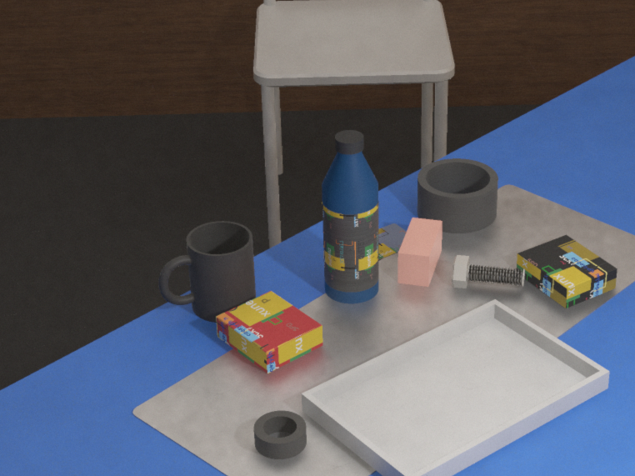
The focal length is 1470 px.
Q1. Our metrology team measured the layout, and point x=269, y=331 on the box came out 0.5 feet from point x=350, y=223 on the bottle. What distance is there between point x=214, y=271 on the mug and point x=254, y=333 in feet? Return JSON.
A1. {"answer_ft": 0.3}

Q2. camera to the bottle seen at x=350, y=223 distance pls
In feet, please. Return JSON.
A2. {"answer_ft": 5.4}

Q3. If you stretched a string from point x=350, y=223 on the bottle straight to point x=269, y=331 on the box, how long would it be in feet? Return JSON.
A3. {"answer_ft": 0.5}

